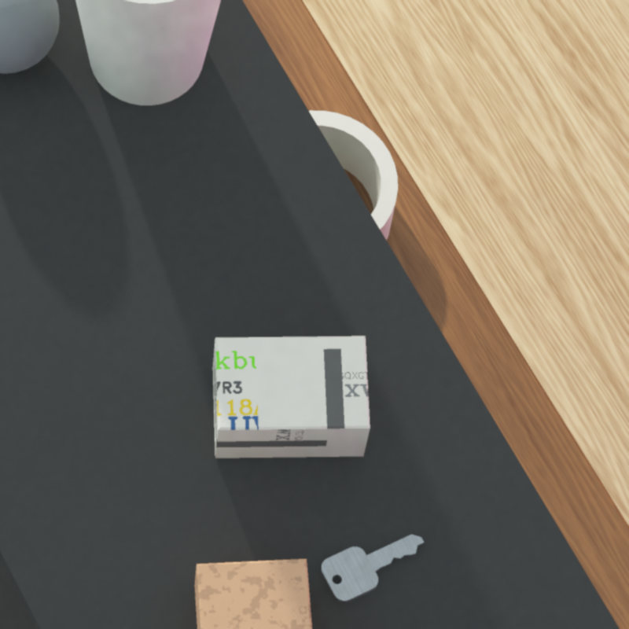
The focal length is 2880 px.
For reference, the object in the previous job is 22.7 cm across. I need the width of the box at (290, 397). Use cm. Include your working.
Distance from the camera ≈ 115.6 cm
Edges: (214, 397), (367, 396)
Apparent size = √((367 − 214)² + (397 − 396)²) = 153 px
True size = distance from the camera × apparent size / focal length = 115.6 × 153 / 2880 = 6.1 cm
